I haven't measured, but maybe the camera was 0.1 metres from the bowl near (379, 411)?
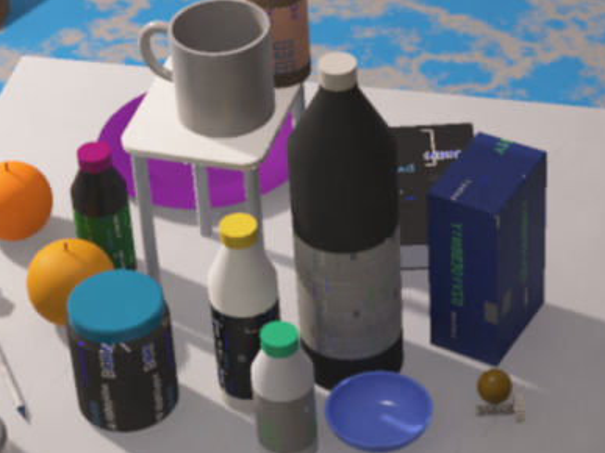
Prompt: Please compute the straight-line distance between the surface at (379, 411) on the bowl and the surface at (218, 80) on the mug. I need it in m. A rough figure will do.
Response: 0.3 metres

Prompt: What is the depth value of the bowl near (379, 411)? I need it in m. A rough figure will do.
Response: 1.8 metres

